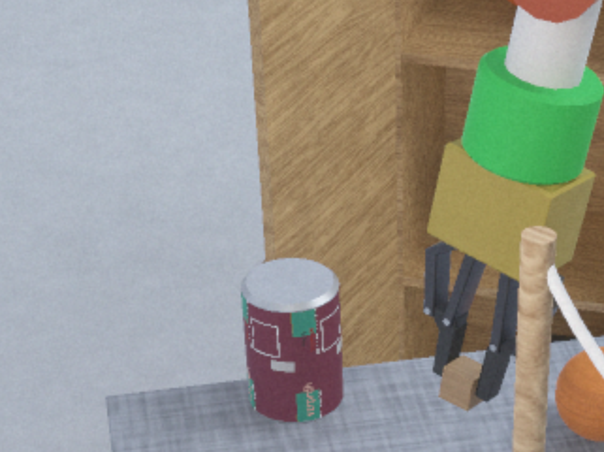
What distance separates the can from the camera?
121.9 centimetres

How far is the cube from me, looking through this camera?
102.4 centimetres

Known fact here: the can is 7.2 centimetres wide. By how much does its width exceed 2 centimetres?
5.2 centimetres

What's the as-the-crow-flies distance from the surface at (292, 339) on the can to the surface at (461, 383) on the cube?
23.7 centimetres

